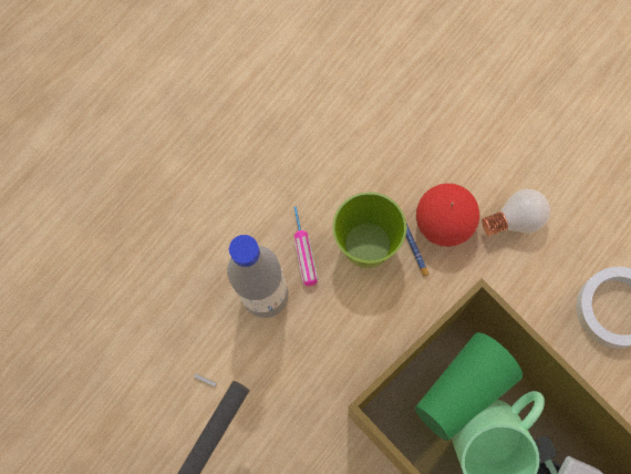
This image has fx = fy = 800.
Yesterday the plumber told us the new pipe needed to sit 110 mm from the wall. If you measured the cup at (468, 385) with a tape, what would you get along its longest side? 116 mm
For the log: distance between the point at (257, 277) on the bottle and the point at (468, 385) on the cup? 254 mm
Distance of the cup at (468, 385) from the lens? 840 mm
